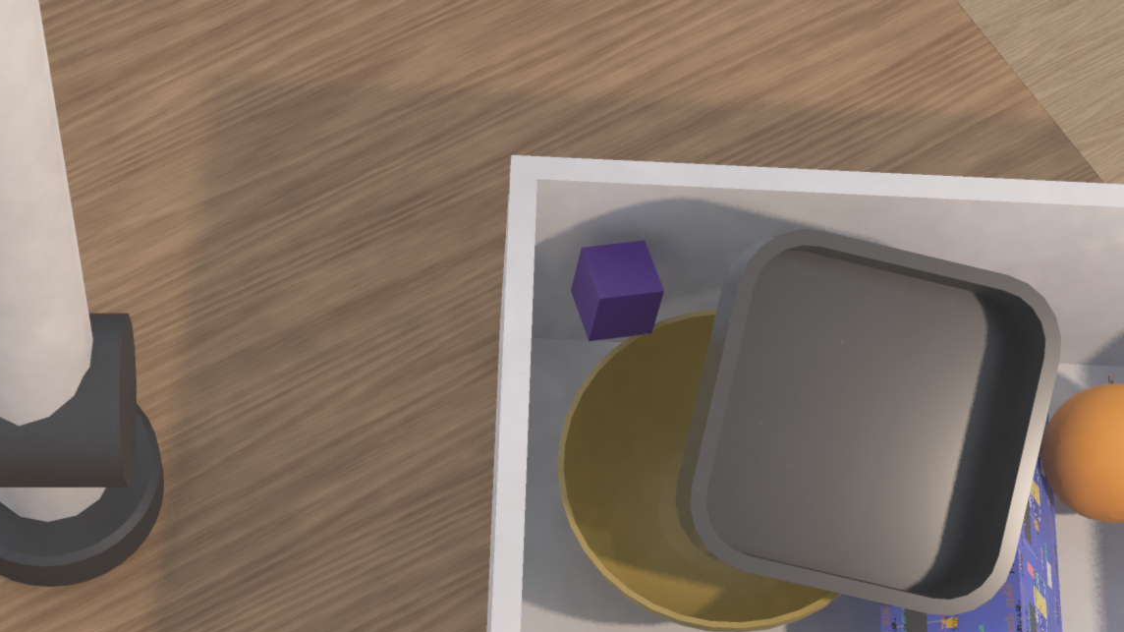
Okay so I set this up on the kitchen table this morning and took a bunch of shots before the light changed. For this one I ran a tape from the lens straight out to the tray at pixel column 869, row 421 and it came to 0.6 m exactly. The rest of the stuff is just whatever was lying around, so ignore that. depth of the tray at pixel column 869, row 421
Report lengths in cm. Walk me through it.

Distance = 60.0 cm (as stated)
So the depth is 60.0 cm.
